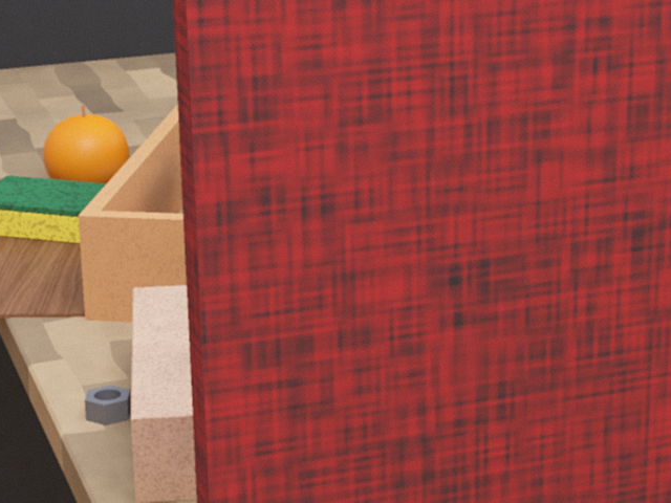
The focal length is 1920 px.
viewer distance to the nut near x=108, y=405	115 centimeters
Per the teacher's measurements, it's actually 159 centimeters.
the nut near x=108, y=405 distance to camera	159 centimeters
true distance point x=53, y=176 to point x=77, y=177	3 centimeters
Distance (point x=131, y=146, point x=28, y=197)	33 centimeters
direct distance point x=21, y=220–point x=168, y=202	15 centimeters
